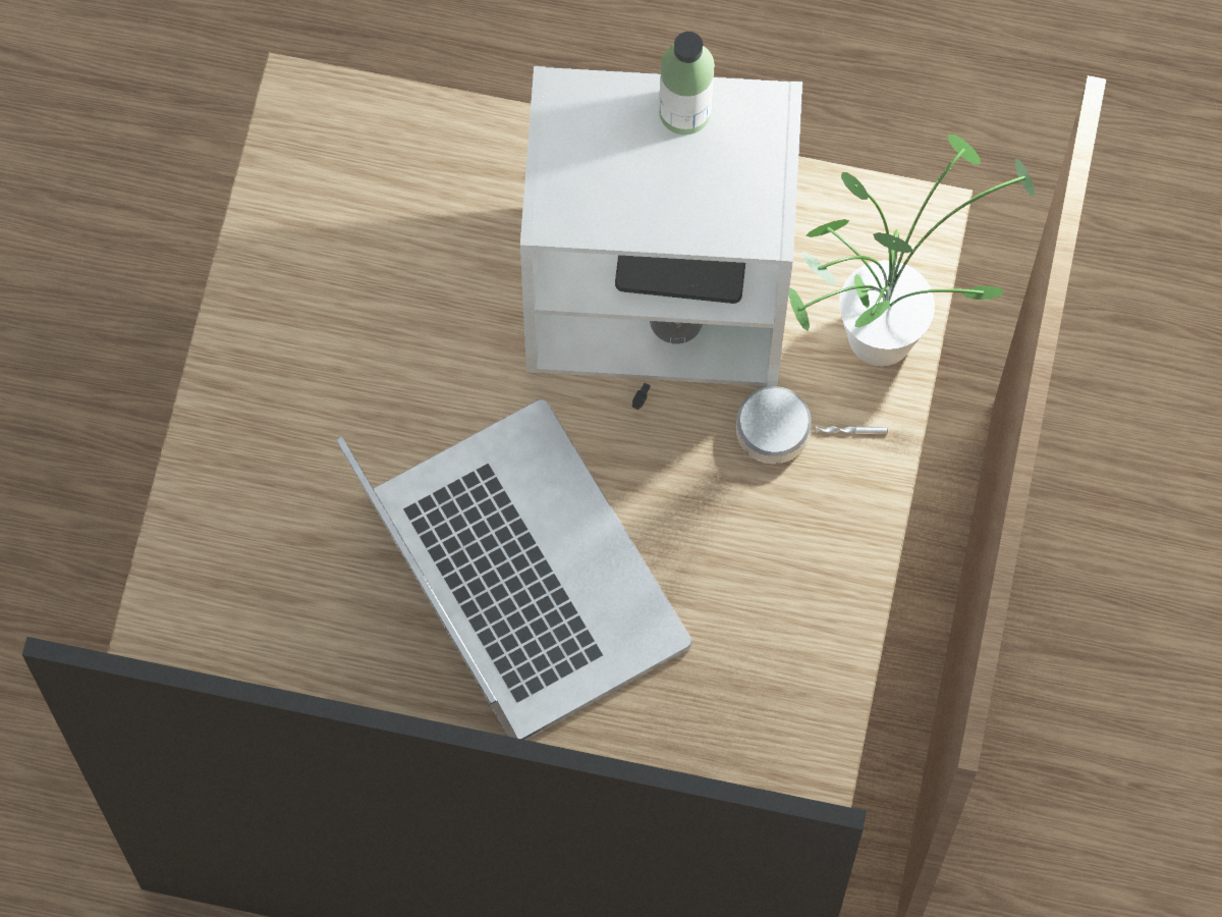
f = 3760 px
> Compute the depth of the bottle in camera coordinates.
approximately 3.91 m
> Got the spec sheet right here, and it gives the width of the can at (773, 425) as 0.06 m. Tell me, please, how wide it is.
0.06 m
